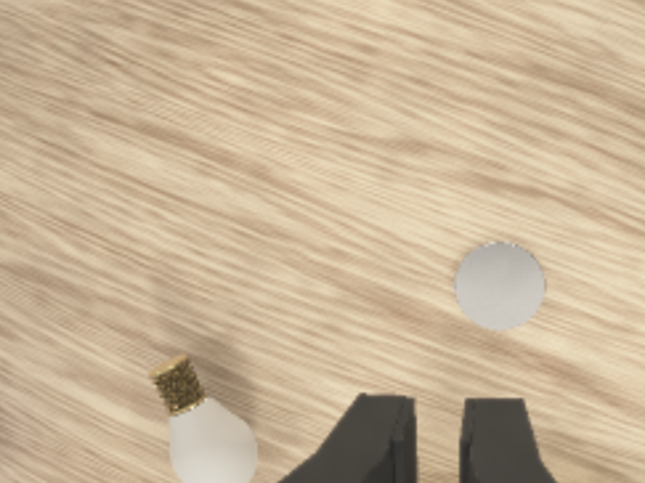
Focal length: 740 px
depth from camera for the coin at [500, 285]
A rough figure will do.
About 20 centimeters.
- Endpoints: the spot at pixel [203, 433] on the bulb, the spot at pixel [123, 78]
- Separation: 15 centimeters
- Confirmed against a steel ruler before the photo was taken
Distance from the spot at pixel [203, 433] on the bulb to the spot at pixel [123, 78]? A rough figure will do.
15 centimeters.
